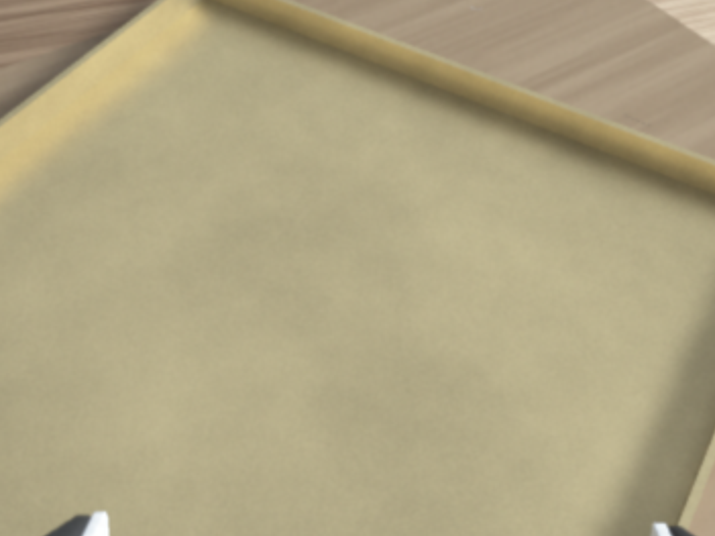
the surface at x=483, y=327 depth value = 9.6 in
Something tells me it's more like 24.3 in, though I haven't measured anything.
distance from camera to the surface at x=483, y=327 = 9.6 in
